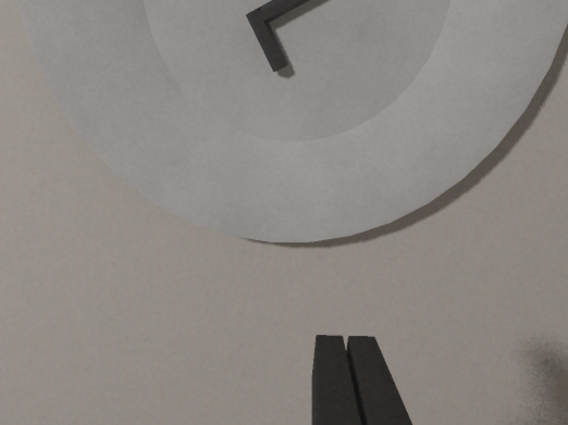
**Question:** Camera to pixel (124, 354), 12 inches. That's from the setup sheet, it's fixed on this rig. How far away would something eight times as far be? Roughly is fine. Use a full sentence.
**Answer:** Going by the figure you gave, it's 96 inches.

